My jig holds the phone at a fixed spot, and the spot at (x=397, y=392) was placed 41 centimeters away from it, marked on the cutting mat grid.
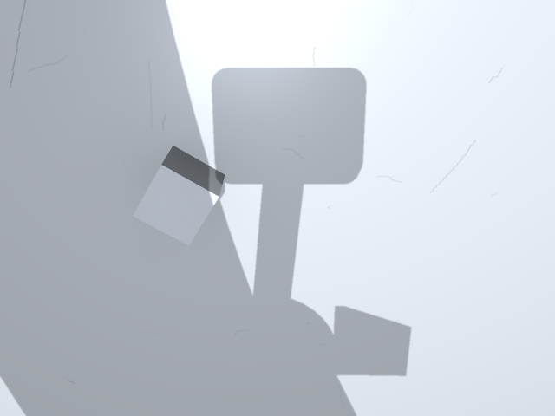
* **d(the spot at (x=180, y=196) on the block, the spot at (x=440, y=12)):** 17.8 centimeters
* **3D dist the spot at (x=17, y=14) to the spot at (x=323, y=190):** 20.3 centimeters
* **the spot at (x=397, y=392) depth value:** 41 centimeters
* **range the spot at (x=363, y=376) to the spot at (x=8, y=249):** 26.5 centimeters
